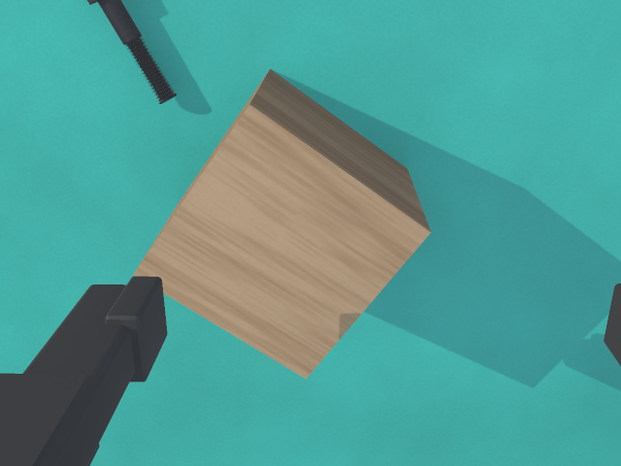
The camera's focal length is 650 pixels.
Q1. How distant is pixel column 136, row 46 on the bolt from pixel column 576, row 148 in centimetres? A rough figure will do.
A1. 14

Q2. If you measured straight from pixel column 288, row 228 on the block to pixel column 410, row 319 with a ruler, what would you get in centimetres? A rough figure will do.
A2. 9

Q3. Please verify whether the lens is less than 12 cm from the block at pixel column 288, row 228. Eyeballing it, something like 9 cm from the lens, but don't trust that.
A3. no

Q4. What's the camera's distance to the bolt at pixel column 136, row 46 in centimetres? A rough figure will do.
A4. 19

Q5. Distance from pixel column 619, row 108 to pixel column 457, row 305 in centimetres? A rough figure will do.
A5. 8

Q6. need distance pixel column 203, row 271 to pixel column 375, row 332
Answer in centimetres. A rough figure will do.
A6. 9

